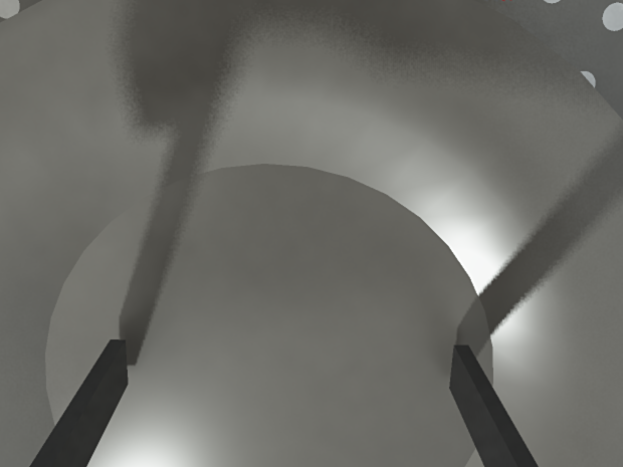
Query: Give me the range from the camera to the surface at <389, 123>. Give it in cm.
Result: 12.2
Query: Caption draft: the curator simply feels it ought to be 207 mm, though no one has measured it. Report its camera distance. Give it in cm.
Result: 12.2
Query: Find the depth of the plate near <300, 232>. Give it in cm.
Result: 13.3
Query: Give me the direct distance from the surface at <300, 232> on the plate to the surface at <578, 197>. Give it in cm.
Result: 5.7
